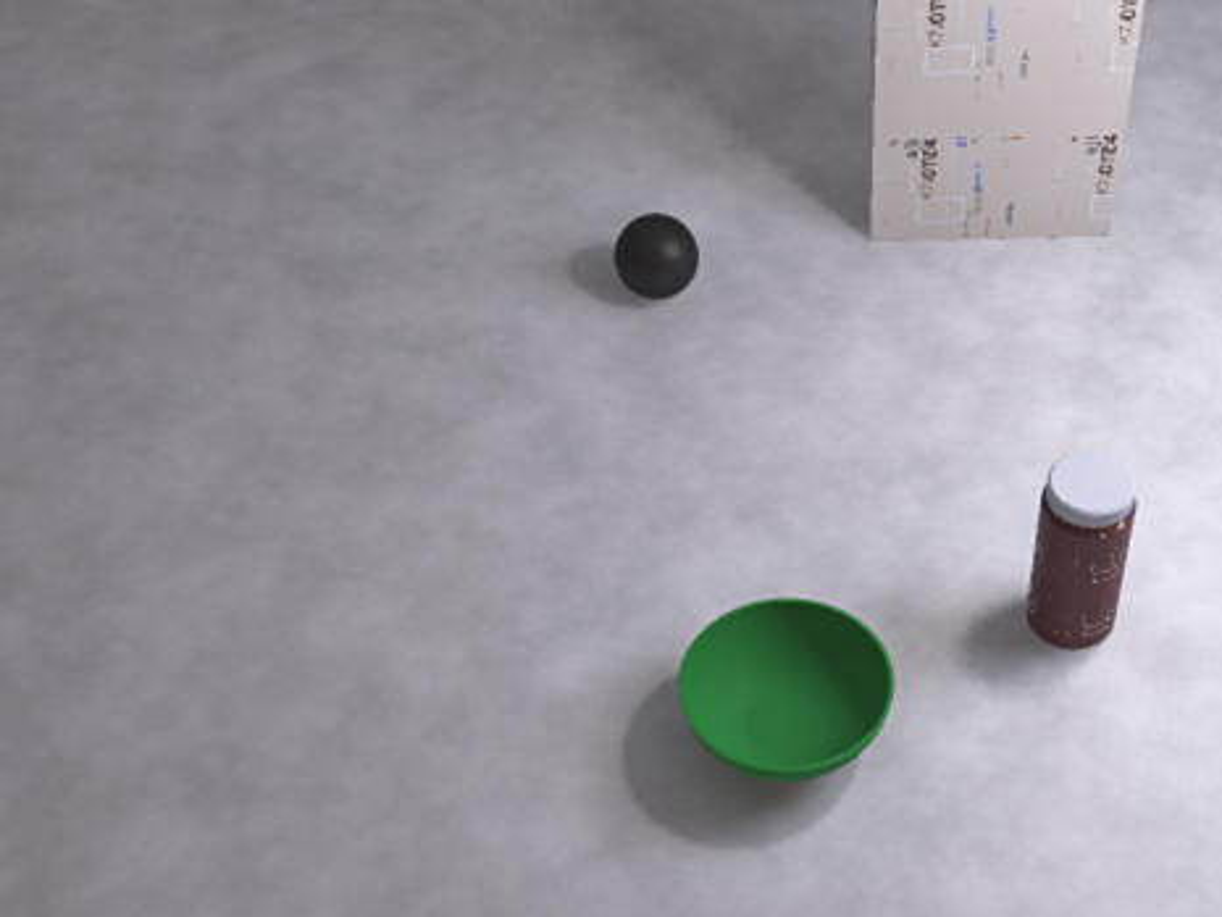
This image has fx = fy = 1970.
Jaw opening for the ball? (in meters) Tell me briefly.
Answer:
0.06 metres
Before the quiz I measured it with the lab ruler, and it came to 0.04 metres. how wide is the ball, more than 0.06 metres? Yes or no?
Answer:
no
